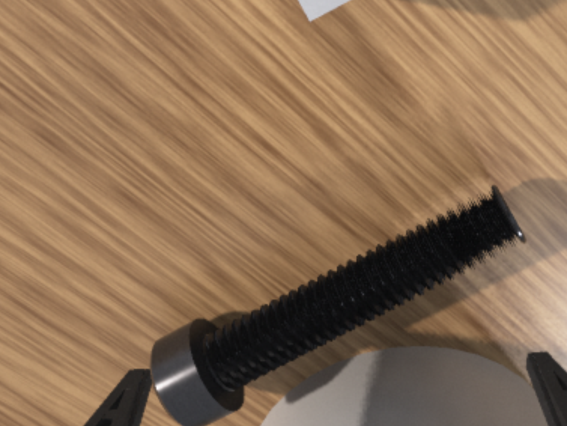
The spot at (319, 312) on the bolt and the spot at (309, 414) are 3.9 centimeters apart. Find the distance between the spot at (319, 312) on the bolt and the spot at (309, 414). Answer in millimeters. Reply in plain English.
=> A straight line from the spot at (319, 312) on the bolt to the spot at (309, 414) would be 39 millimetres long.
